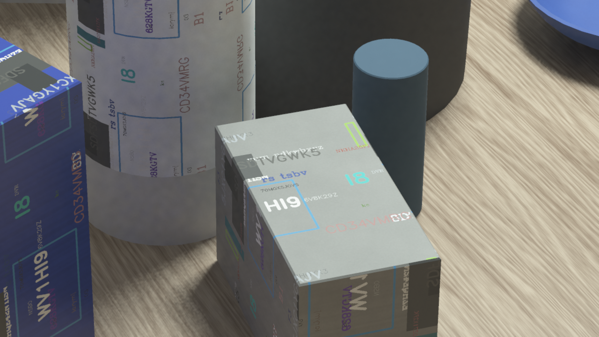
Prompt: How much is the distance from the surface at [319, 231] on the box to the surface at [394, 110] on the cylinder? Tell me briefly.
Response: Approximately 12 cm.

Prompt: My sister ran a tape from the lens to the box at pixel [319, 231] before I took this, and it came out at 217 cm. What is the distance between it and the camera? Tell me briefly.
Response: You said it's 217 cm.

